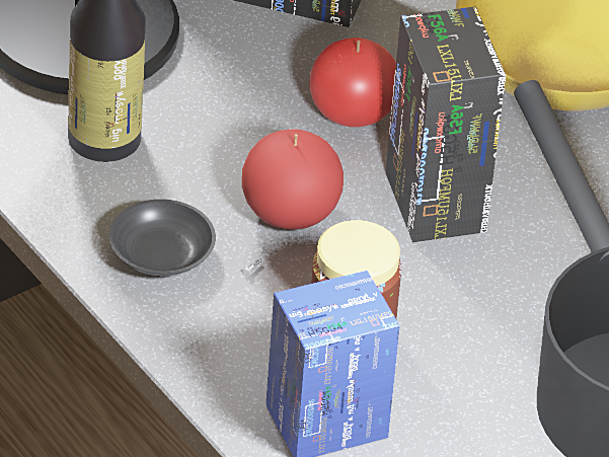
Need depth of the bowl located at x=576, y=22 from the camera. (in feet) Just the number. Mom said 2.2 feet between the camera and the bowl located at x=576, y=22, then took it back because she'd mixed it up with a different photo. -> 11.1
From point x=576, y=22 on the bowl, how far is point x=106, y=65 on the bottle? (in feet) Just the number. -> 1.5
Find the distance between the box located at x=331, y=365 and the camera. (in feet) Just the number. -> 9.7
